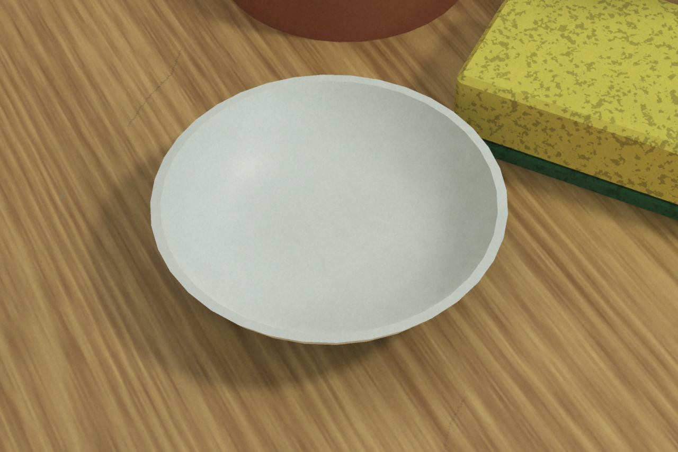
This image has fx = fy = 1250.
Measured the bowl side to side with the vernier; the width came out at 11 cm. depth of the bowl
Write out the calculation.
True span = 11.0 cm, as given
Edge pixels: (150, 204), (507, 215)
Apparent span = √((507 - 150)² + (215 - 204)²) = 357 px
Depth = focal length × true span / apparent span = 1250 × 11.0 / 357 = 38.5 cm
